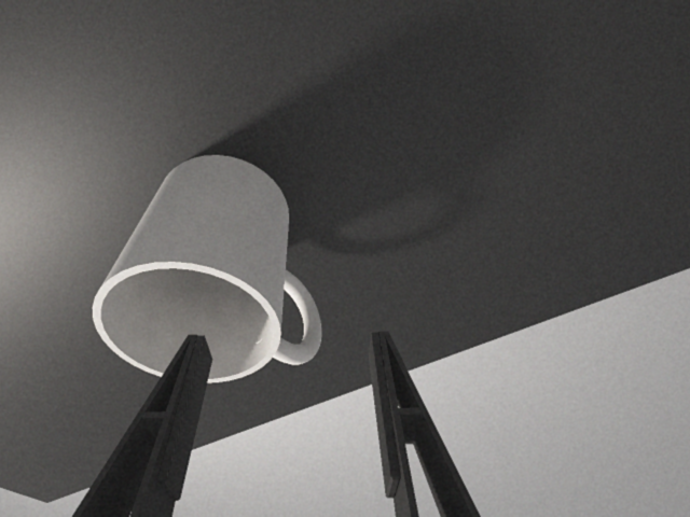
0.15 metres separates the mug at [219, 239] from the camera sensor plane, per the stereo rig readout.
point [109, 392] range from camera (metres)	0.331
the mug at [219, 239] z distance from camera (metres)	0.15
